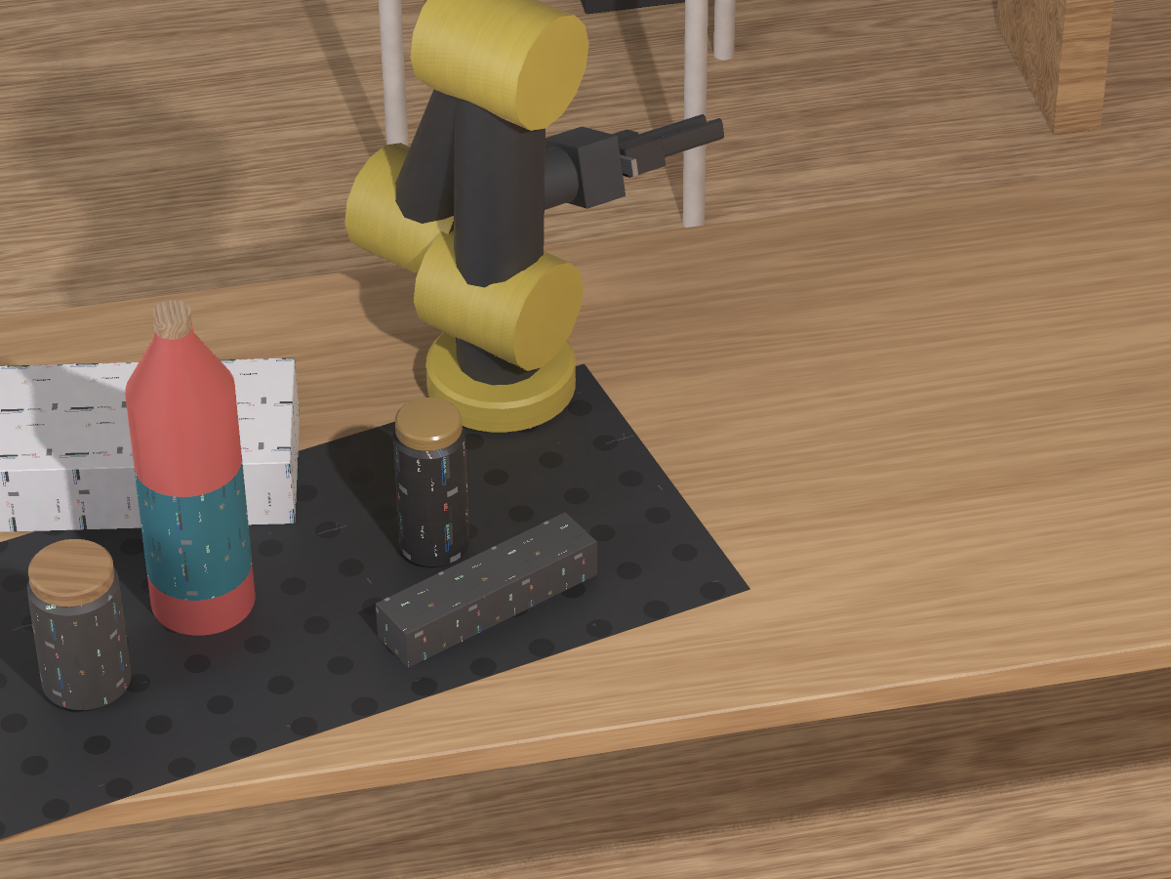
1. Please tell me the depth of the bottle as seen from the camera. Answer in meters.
2.85 meters
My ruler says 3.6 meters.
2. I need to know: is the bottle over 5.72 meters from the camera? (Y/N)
N
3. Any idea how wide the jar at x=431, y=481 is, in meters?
0.08 meters
